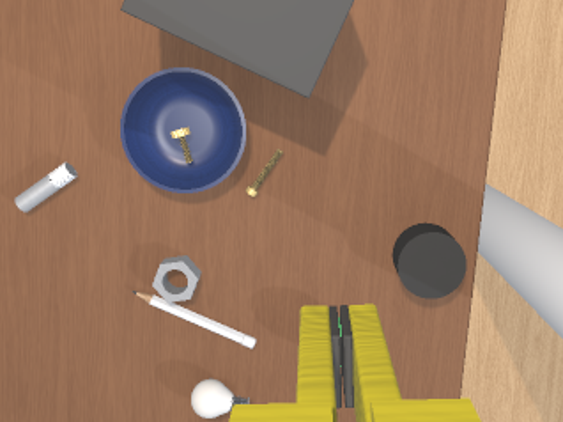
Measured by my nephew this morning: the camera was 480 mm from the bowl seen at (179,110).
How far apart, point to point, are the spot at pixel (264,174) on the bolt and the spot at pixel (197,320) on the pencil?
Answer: approximately 132 mm
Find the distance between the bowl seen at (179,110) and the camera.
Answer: 480 mm
